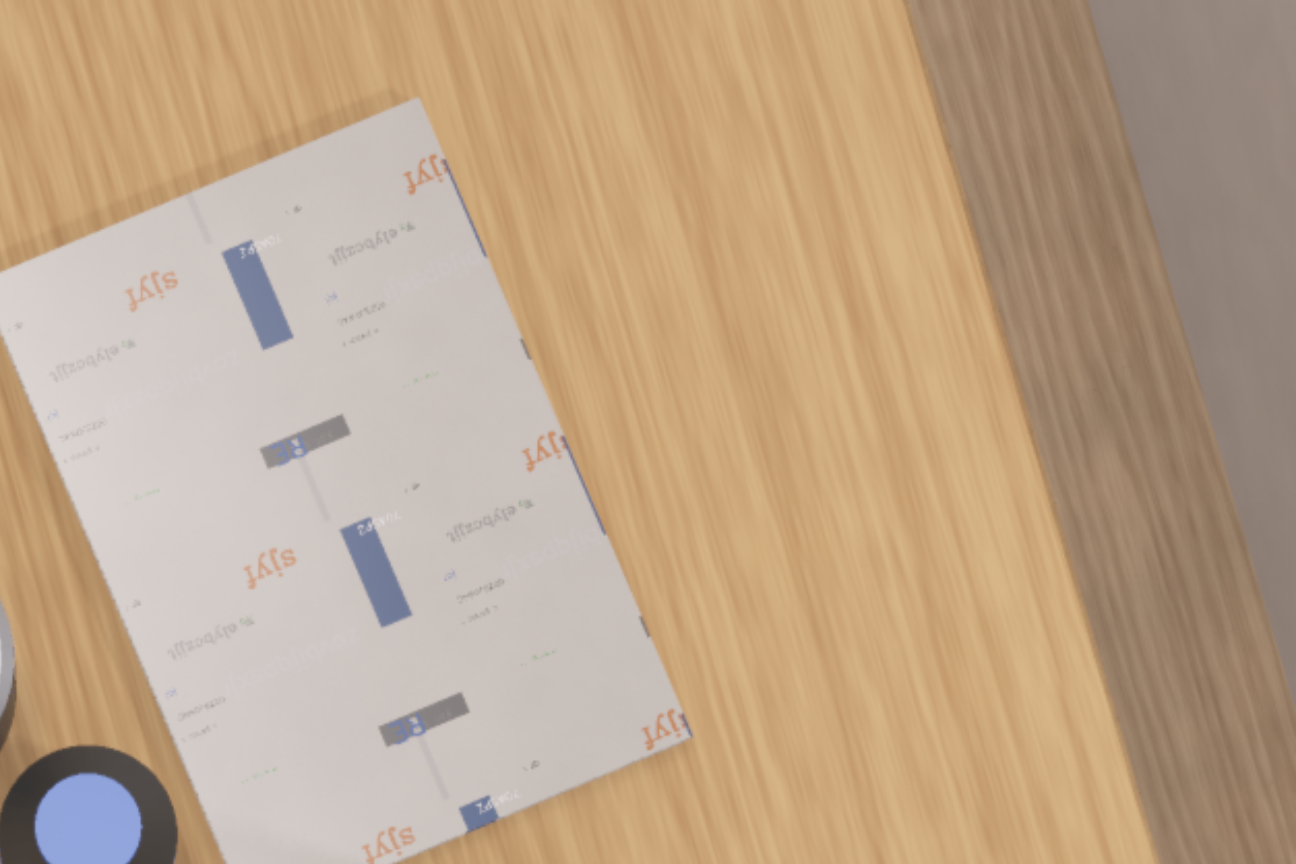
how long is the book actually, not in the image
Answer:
0.7 ft.
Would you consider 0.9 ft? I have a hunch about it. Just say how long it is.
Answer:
0.7 ft.
